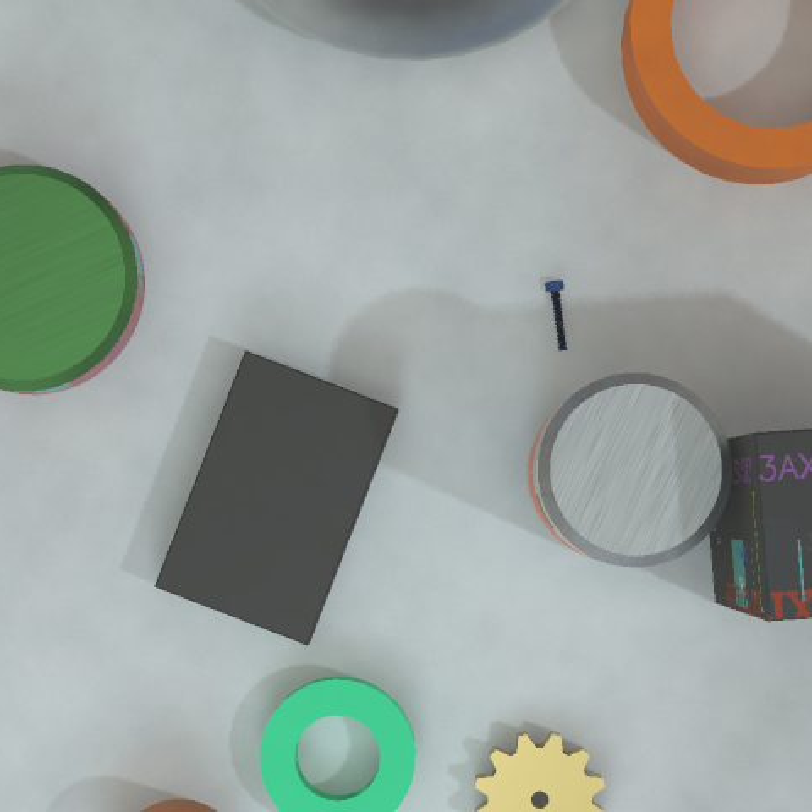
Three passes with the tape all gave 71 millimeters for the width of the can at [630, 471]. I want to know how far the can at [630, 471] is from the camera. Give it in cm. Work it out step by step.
Physical size ≈ 7.1 cm, as given
Endpoints: (559, 543), (701, 401)
Size in pixels = √((701 − 559)² + (543 − 401)²) = 201 px
Focal length ≈ 2620 px
Depth = focal length × physical size / size in pixels = 2620 × 7.1 / 201 = 92.5 cm
